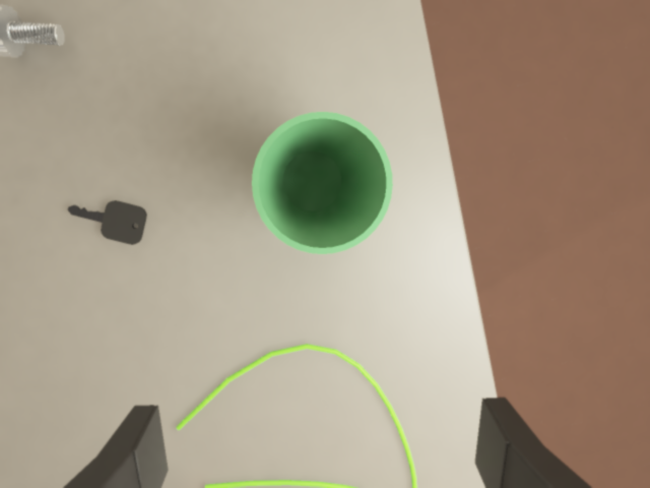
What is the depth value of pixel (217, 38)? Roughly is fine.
about 30 cm
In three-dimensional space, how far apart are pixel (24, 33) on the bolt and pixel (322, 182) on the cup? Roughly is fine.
about 20 cm
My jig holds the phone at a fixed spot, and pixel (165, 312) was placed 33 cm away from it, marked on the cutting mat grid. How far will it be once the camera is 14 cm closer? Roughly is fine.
19 cm
